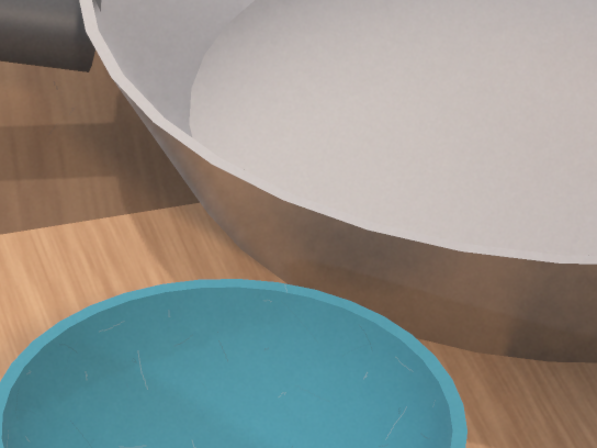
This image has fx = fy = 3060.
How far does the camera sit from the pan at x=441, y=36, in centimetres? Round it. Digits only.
79
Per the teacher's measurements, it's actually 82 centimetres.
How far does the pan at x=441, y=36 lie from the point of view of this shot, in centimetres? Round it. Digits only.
82
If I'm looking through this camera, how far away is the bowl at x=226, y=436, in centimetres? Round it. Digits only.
68
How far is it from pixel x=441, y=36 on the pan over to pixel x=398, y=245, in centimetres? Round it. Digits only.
15
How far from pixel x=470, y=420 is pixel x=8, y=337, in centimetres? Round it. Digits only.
11
